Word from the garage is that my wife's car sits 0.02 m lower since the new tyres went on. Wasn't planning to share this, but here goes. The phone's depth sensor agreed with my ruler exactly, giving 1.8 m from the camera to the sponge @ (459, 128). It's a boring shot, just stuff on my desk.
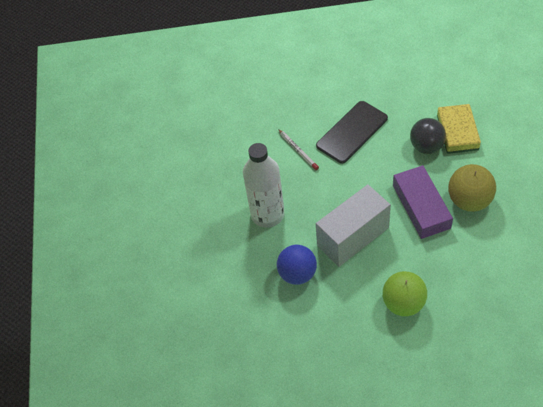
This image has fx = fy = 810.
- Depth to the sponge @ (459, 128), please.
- 1.8 m
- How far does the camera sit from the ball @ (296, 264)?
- Roughly 1.56 m
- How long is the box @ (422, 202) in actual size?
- Roughly 0.15 m
